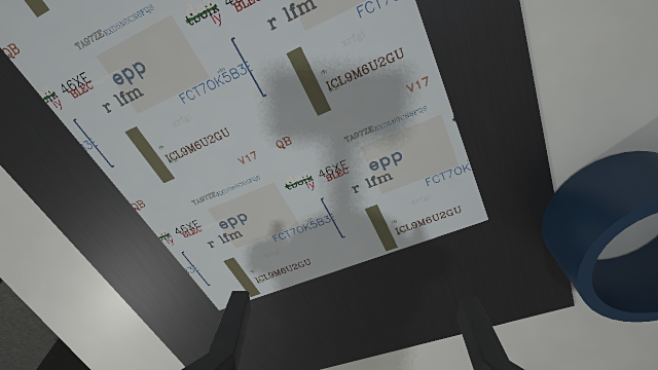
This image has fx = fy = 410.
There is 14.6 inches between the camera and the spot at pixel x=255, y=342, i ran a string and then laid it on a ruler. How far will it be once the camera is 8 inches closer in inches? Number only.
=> 6.6
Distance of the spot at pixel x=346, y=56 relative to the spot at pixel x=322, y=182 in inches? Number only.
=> 3.4
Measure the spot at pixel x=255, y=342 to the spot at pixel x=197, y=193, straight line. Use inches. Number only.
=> 6.3
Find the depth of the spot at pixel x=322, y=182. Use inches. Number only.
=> 11.2
